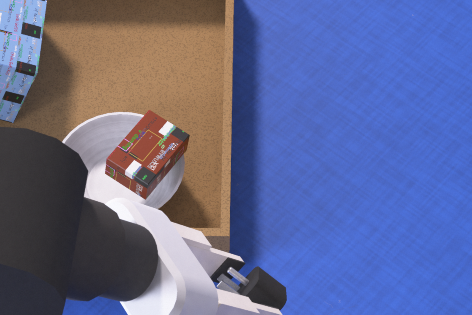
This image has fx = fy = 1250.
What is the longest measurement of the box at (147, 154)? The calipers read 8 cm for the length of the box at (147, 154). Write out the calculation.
Physical span = 8.0 cm (from the question)
So the length is 8.0 cm.
